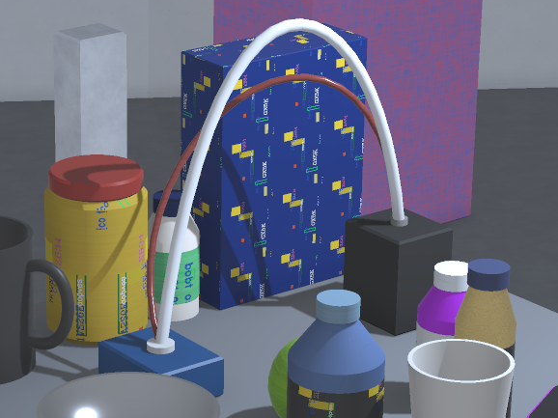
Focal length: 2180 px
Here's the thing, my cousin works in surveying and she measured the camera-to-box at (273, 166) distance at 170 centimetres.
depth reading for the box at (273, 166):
170 centimetres
